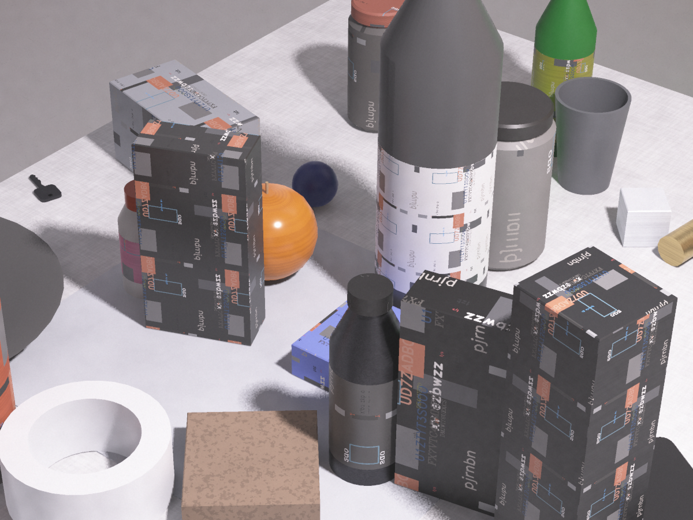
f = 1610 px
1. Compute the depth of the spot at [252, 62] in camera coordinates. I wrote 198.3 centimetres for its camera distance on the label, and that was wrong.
161.3 centimetres
